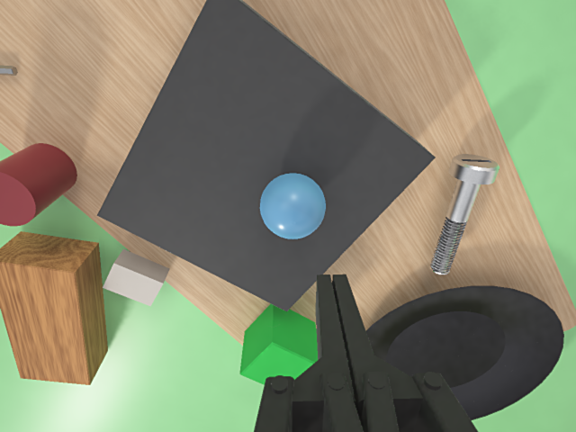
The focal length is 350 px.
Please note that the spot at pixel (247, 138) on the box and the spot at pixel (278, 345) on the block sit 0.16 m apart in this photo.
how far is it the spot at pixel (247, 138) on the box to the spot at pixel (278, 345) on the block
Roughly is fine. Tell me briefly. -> I get 0.16 m.
